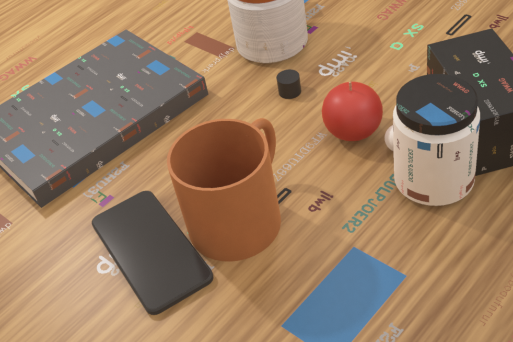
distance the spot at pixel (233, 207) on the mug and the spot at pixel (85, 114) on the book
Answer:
about 275 mm
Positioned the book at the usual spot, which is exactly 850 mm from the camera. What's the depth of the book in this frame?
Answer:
850 mm
